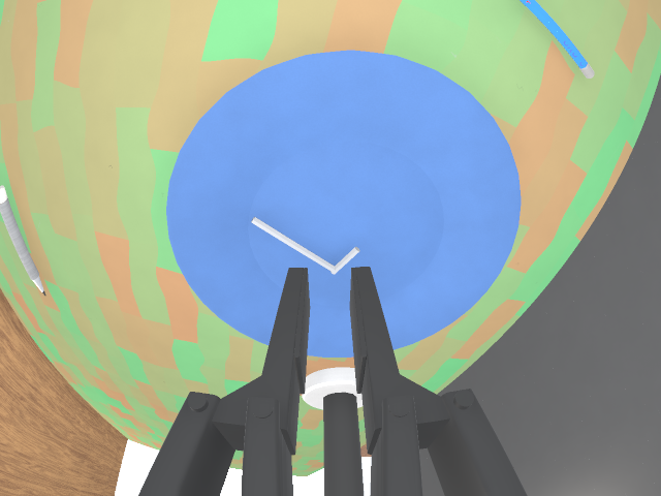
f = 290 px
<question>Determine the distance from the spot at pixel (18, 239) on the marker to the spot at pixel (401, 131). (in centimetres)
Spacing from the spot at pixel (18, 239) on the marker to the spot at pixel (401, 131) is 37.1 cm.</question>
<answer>From what you told me, 37.1 cm.</answer>
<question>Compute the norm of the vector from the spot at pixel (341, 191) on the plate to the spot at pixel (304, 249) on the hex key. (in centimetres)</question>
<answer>4.7 cm</answer>
